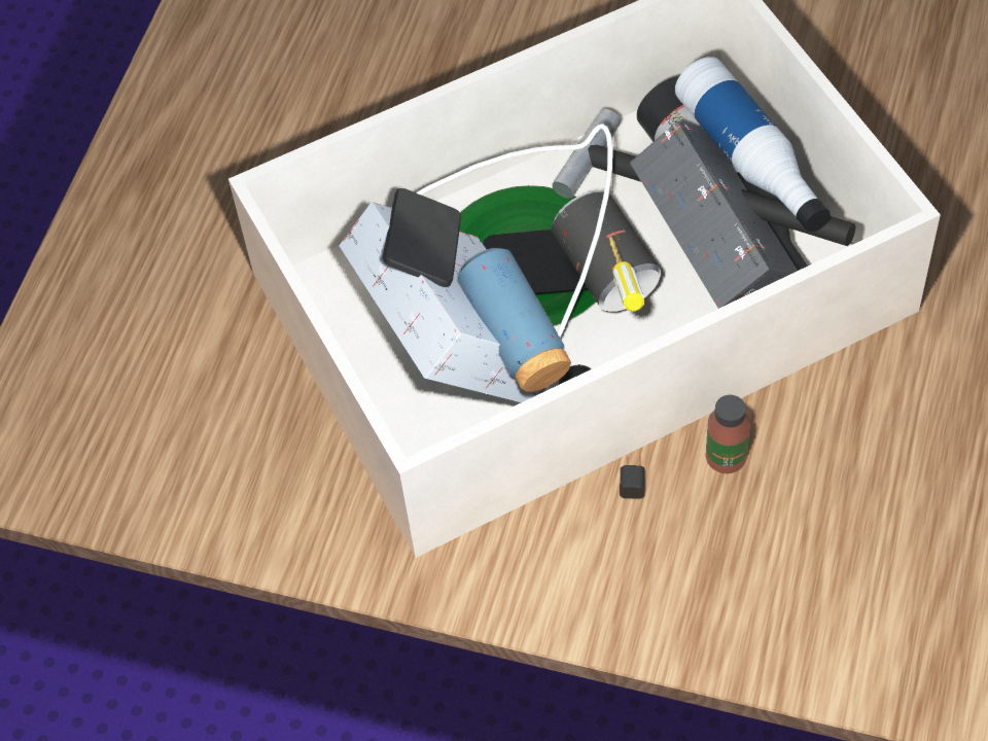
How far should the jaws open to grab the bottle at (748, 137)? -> Around 0.06 meters
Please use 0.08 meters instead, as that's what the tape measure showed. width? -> 0.08 meters
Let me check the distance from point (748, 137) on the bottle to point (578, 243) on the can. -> Around 0.28 meters
